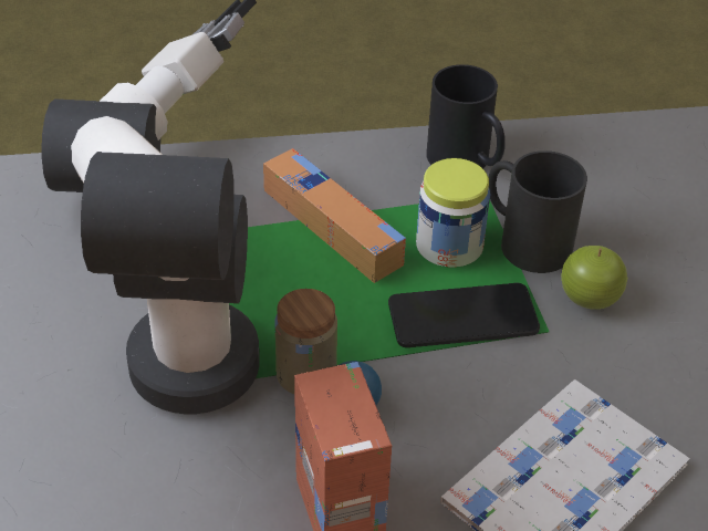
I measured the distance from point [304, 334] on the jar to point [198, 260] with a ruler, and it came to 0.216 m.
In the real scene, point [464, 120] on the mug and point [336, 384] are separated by 0.491 m, point to point.
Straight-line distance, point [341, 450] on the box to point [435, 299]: 0.363 m.
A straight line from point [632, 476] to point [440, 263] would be 0.335 m long.
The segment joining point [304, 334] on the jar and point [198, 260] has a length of 0.216 m.
